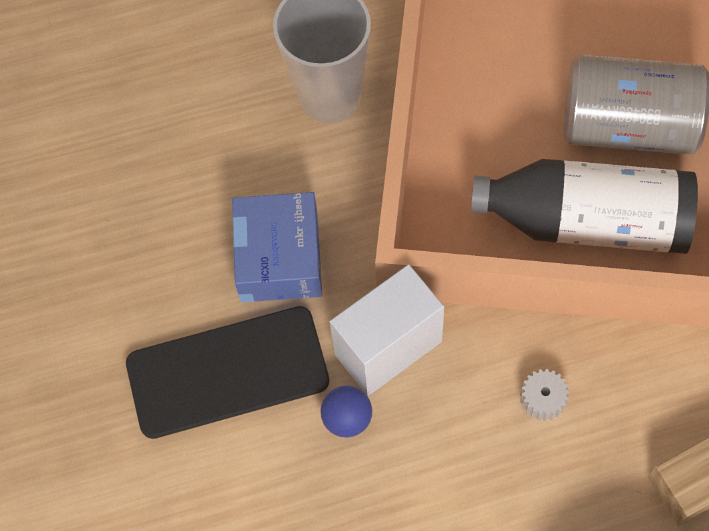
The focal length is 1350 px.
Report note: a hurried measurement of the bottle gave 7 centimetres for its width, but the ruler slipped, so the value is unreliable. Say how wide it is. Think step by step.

Depth: about 106.5 cm
Endpoints: (580, 243), (588, 163)
Size in pixels = sqrt((588 - 580)^2 + (243 - 163)^2) = 80 px
Real size = depth * size in pixels / focal length = 106.5 * 80 / 1350 = 6.3 cm
